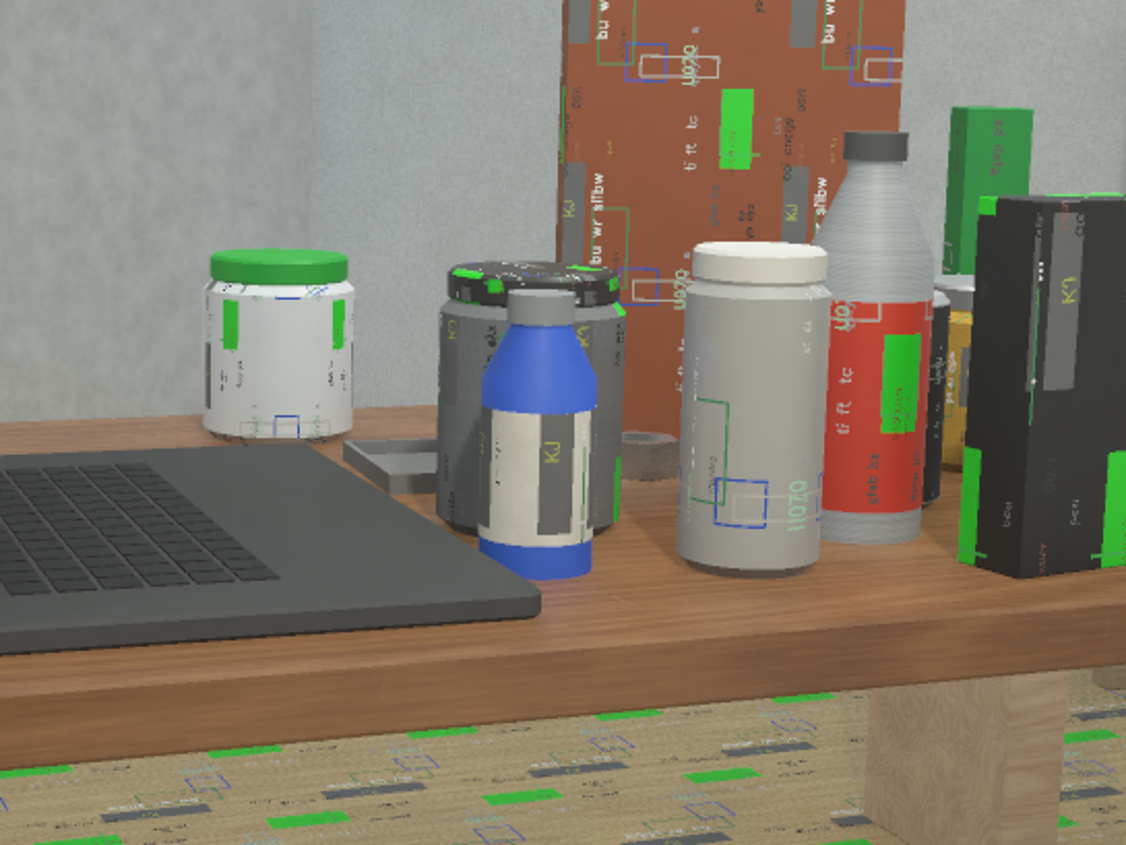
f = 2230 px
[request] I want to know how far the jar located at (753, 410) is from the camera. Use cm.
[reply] 96.9 cm
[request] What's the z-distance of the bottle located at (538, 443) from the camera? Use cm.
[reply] 96.9 cm
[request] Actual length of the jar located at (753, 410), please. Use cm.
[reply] 14.7 cm
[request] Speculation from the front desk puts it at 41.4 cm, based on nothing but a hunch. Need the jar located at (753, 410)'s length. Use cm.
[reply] 14.7 cm
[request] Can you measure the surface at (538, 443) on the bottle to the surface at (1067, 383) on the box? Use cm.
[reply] 23.8 cm
